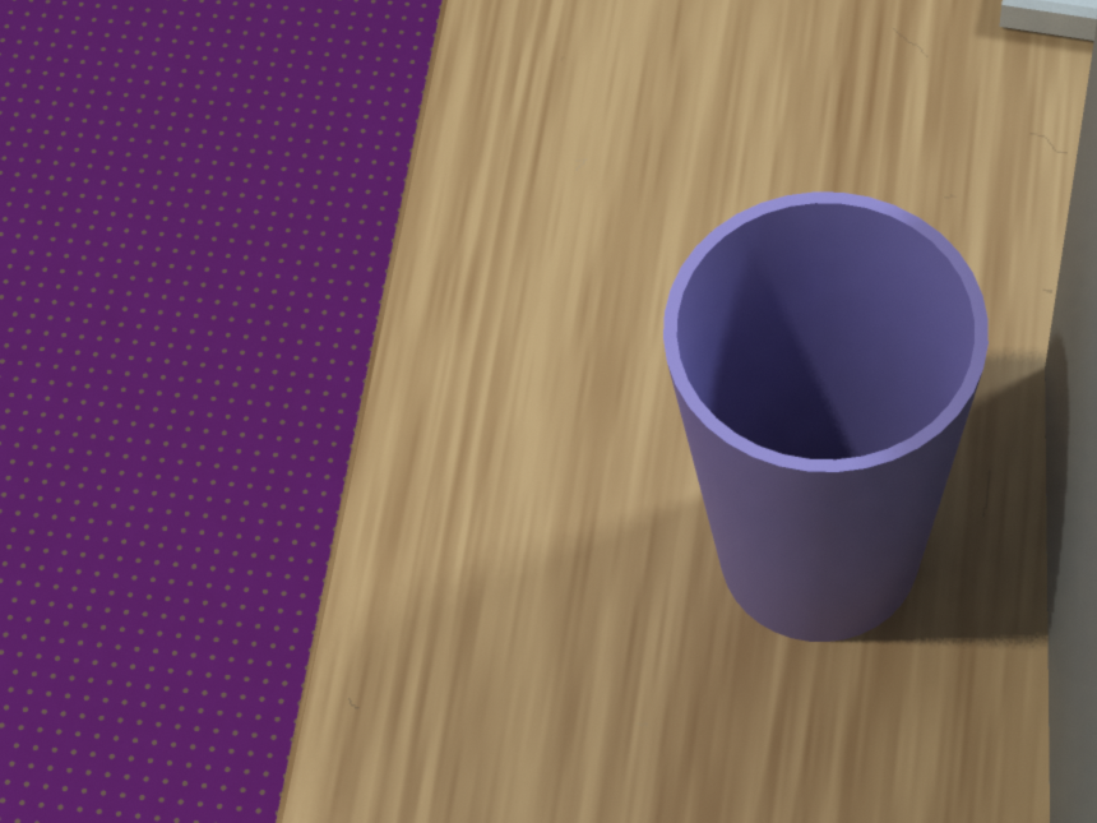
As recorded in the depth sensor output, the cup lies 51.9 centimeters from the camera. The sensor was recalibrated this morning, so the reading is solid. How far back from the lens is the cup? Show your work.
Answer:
Depth = 51.9 cm (your figure)
No estimate is needed, so the answer is 51.9 cm.
